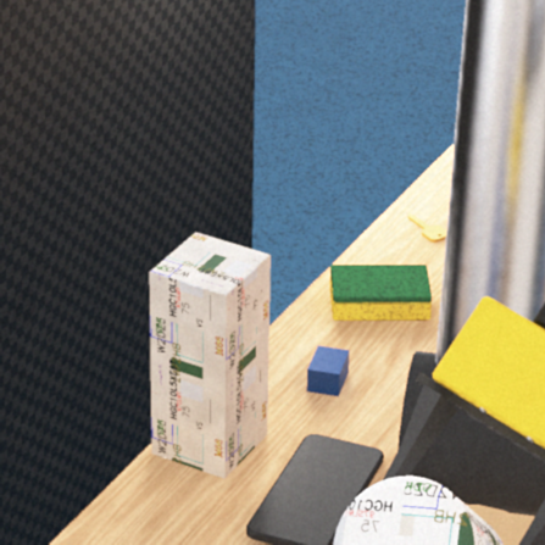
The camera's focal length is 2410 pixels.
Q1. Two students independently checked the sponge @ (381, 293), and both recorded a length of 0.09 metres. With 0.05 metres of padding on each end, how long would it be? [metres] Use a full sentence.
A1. It works out to 0.19 metres.

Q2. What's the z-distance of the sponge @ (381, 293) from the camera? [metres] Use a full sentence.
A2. Seen from the camera, the sponge @ (381, 293) lies at a depth of 2.16 metres.

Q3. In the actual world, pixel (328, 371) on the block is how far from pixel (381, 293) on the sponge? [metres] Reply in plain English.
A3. Straight-line distance, pixel (328, 371) on the block to pixel (381, 293) on the sponge: 0.13 metres.

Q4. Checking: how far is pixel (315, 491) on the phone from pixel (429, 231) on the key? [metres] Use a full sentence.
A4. Between pixel (315, 491) on the phone and pixel (429, 231) on the key, the distance is 0.44 metres.

